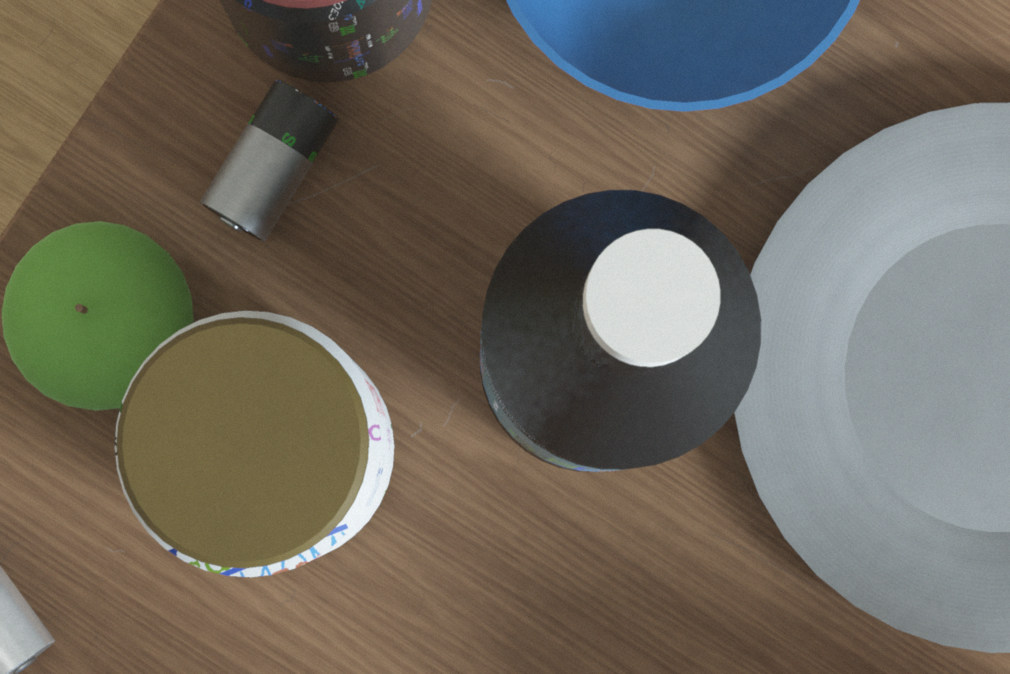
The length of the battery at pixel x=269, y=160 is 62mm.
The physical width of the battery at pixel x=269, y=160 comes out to 31mm.
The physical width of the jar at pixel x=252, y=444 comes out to 96mm.
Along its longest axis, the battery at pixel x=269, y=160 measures 62mm.
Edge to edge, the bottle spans 90mm.
